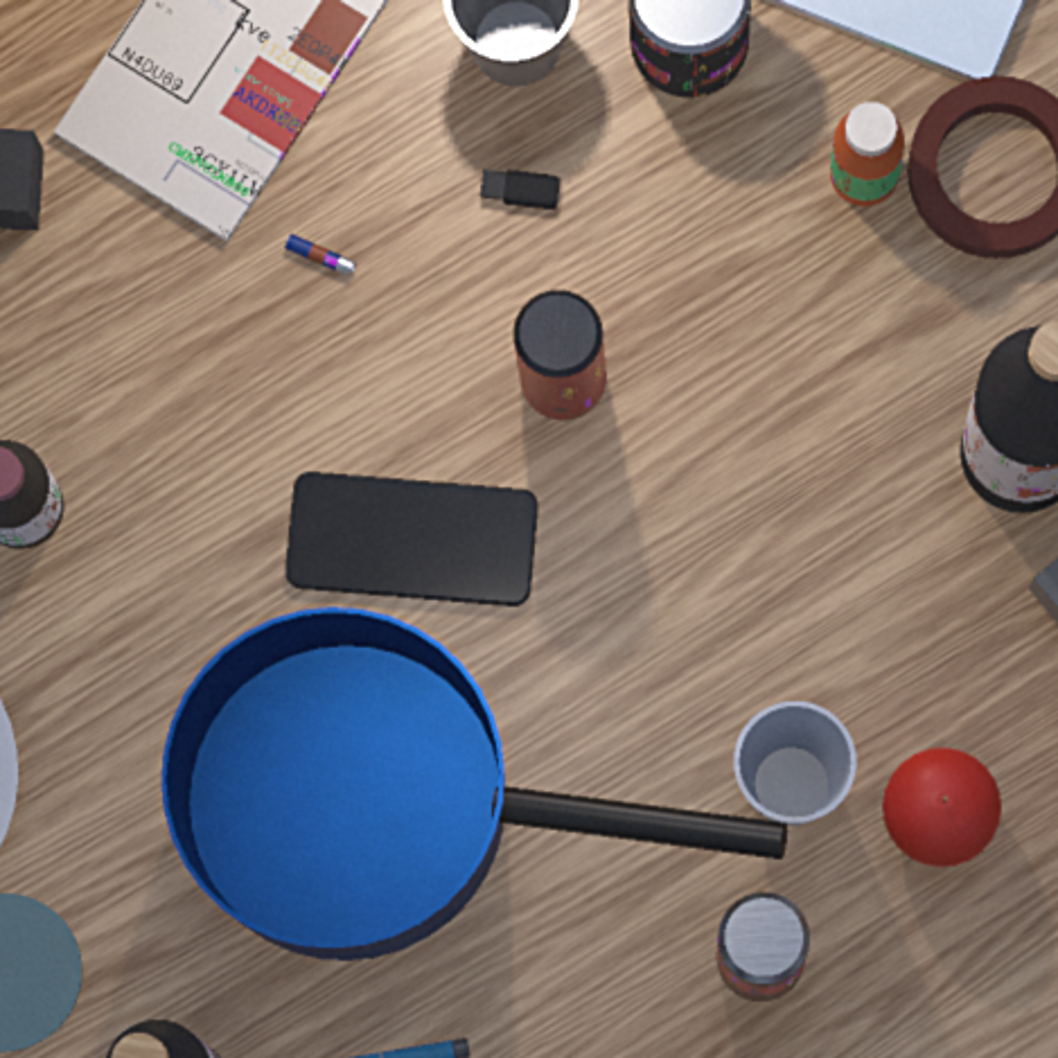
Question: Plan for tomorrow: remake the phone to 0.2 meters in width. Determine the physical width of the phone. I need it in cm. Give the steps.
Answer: Distance from the camera ≈ 301.0 cm
Edge pixels: (407, 595), (416, 481)
Size in pixels = √((416 - 407)² + (595 - 481)²) = 114 px
Focal length ≈ 4940 px
Physical size = distance from the camera · size in pixels / focal length = 301.0 · 114 / 4940 = 6.9 cm
